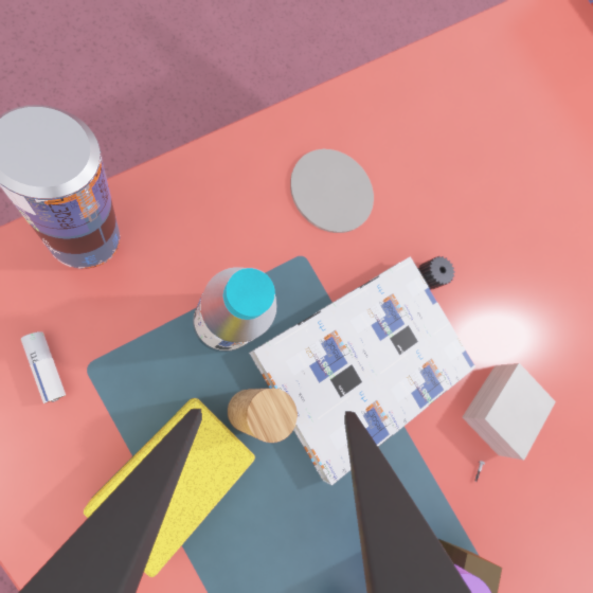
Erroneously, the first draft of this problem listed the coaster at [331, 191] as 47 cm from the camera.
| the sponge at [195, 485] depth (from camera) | 28.7 cm |
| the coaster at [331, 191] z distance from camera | 41 cm |
